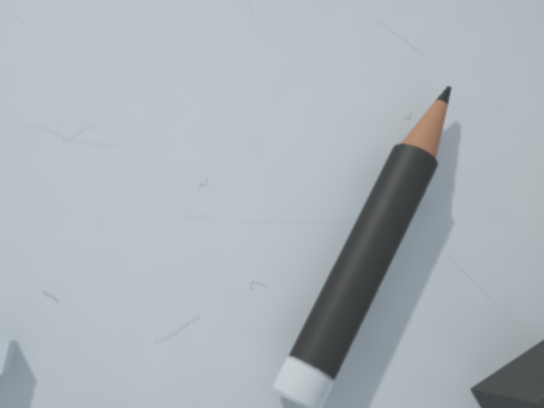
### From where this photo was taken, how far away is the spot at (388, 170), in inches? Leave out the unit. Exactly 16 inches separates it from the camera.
16

